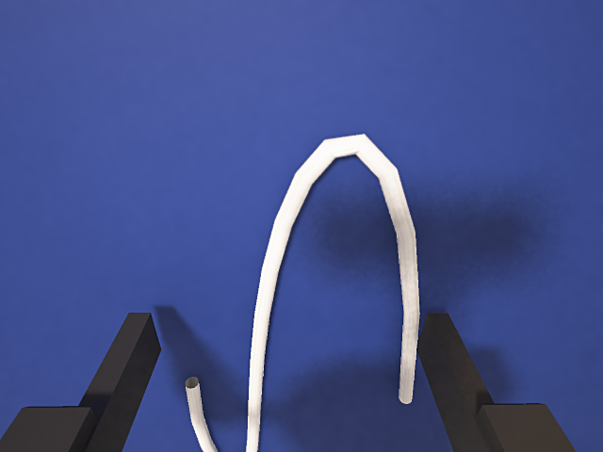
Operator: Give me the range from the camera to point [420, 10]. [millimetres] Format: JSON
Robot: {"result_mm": 91}
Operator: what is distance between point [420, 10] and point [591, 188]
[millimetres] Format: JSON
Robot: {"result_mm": 84}
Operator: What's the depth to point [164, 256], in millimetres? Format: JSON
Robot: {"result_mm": 132}
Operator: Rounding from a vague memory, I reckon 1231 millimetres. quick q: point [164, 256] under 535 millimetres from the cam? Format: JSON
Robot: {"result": true}
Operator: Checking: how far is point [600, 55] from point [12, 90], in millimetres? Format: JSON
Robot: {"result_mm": 167}
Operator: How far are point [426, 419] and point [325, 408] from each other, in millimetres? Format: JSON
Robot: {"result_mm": 56}
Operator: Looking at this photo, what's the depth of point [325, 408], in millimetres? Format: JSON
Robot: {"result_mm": 183}
